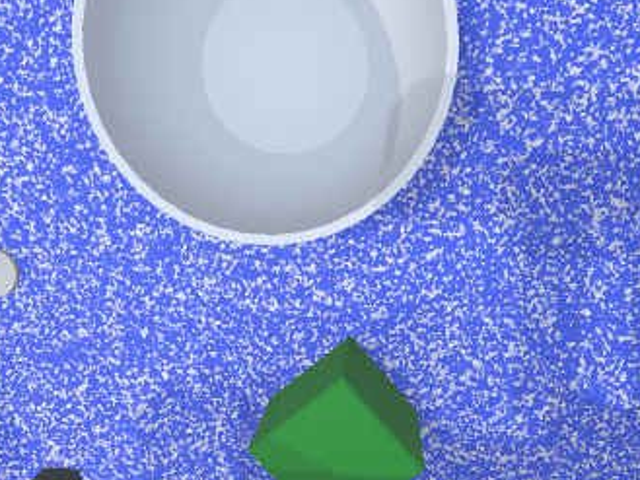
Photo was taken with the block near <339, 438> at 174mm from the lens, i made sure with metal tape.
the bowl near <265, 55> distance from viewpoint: 191mm
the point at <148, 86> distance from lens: 184mm
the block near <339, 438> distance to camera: 174mm
